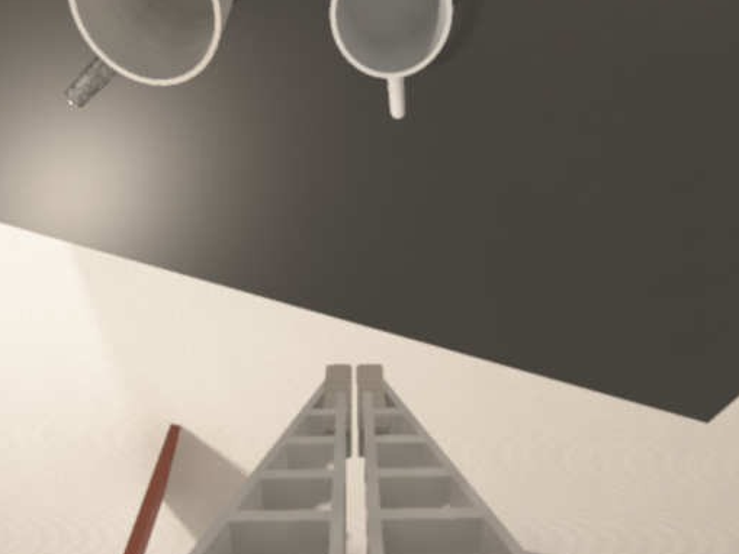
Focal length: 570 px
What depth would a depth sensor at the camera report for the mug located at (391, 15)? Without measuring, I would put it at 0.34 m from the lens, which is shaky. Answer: around 0.4 m
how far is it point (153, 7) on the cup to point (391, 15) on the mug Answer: around 0.16 m
